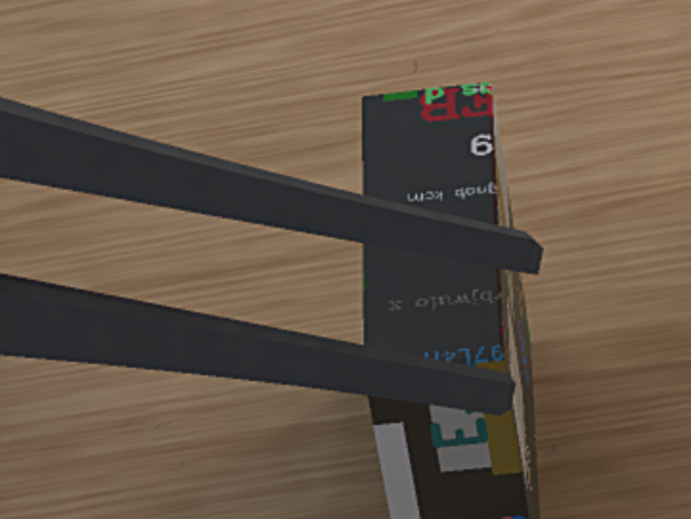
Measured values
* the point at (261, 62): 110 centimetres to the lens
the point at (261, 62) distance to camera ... 110 centimetres
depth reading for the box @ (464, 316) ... 88.3 centimetres
